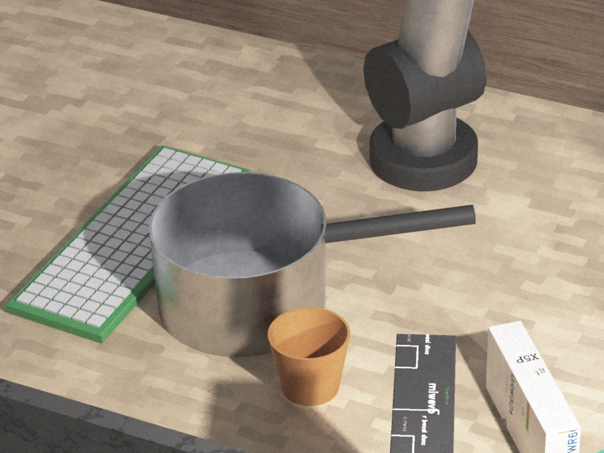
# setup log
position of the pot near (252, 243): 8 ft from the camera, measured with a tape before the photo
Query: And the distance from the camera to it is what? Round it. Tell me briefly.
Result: The pot near (252, 243) is at a depth of 8 ft.
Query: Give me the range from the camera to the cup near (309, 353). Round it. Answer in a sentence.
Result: Seen from the camera, the cup near (309, 353) lies at a depth of 7 ft.
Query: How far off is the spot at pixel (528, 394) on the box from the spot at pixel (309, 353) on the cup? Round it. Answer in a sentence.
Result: The distance from the spot at pixel (309, 353) on the cup to the spot at pixel (528, 394) on the box is 1 ft.
